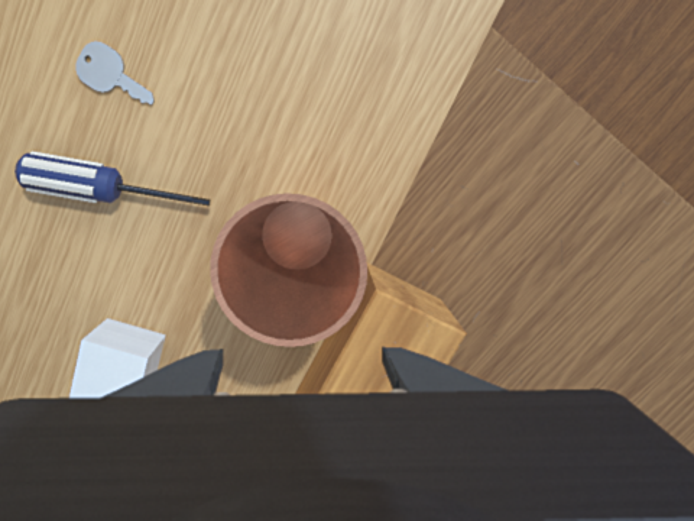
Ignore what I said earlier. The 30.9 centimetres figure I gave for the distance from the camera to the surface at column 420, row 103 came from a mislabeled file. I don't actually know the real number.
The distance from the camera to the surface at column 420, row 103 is 30.3 centimetres.
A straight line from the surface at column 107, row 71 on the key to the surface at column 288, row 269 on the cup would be 14.7 centimetres long.
